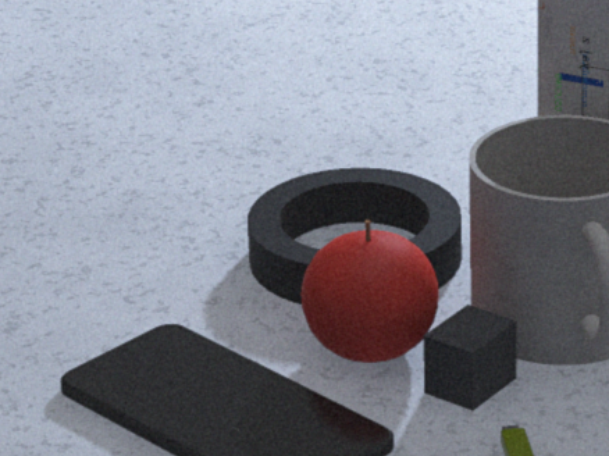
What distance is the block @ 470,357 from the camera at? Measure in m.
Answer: 1.39 m
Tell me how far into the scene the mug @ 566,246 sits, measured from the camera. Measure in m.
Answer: 1.4 m
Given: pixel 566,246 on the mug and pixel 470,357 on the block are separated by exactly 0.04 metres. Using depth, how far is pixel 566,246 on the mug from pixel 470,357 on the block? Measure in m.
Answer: 0.04 m
